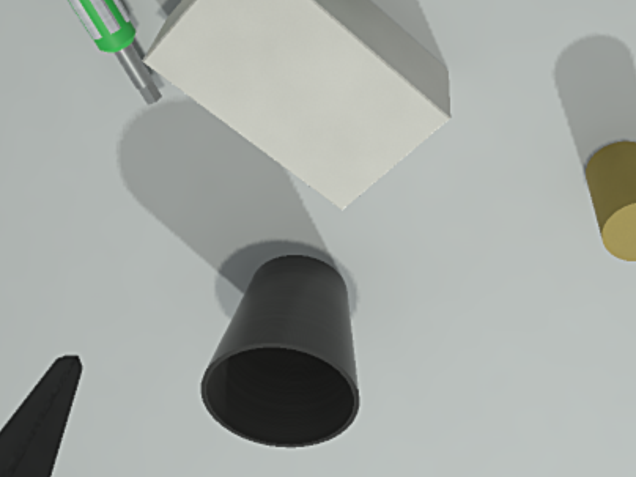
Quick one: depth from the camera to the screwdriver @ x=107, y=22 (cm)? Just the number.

39.5

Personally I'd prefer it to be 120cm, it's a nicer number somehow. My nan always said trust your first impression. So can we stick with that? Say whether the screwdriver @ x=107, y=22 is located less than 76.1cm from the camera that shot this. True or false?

true

